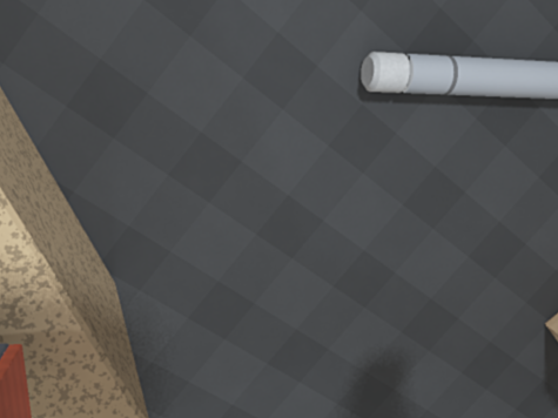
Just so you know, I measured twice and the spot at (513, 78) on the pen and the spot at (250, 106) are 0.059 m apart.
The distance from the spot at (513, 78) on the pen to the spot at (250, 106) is 0.059 m.
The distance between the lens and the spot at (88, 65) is 0.148 m.
